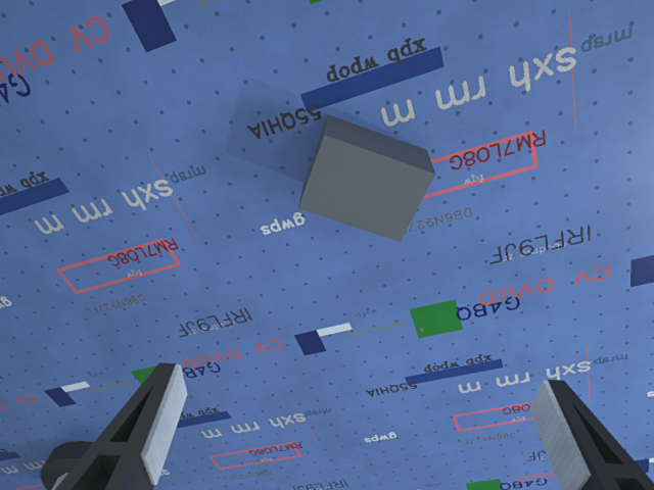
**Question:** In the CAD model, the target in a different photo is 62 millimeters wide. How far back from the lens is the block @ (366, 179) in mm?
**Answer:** 227 mm

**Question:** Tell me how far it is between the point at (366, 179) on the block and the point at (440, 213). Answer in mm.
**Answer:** 68 mm

